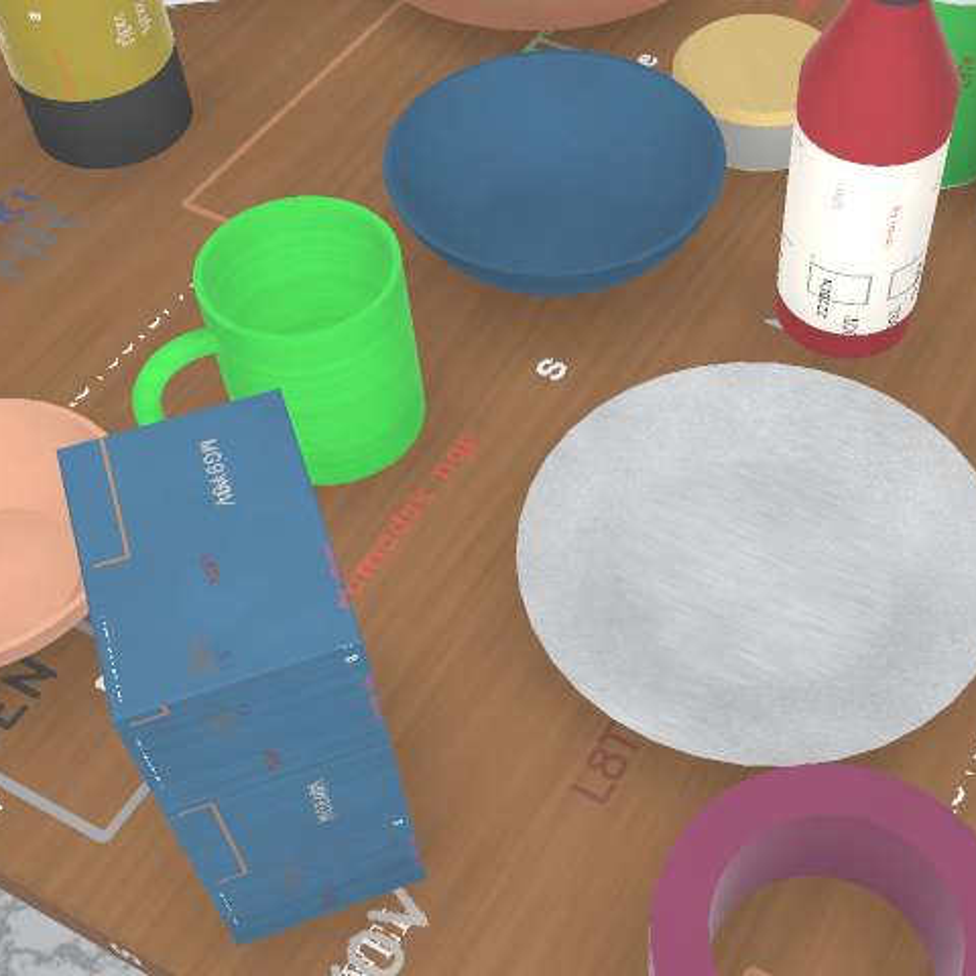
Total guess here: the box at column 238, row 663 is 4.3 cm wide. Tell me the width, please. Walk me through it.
Distance from the camera: about 38.0 cm
Edge pixels: (110, 707), (361, 638)
Size in the image = sqrt((361 - 110)^2 + (707 - 638)^2) = 260 px
Focal length: about 1510 px
Physical size = distance from the camera * size in the image / focal length = 38.0 * 260 / 1510 = 6.5 cm
